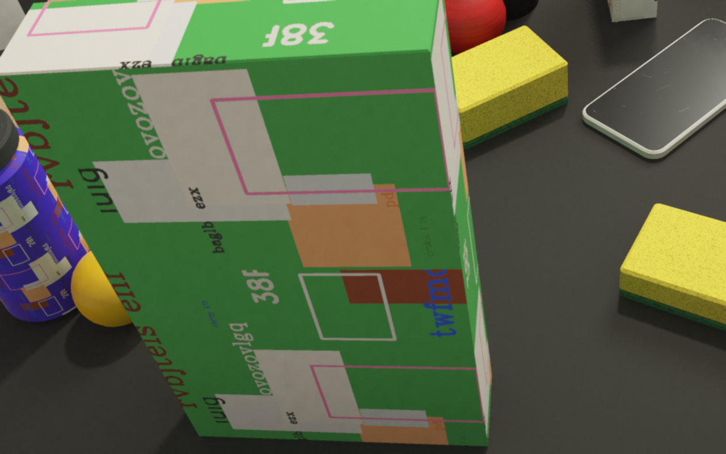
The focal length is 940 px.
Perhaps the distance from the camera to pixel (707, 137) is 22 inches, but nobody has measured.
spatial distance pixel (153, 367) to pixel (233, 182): 10 inches
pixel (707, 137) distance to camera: 27 inches
